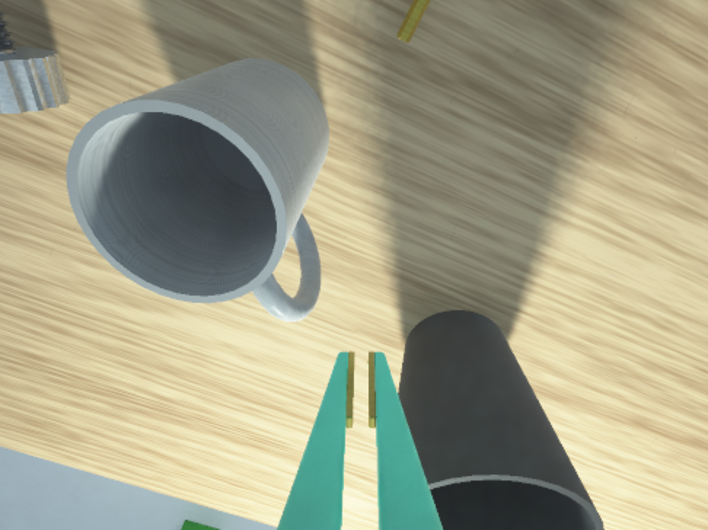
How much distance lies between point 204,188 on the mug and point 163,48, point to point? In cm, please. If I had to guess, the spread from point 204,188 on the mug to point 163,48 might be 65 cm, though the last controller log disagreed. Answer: 6.5 cm
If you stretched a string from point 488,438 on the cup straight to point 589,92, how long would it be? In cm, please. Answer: 15.6 cm
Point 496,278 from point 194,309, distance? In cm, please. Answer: 18.7 cm
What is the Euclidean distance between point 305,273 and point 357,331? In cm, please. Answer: 8.7 cm
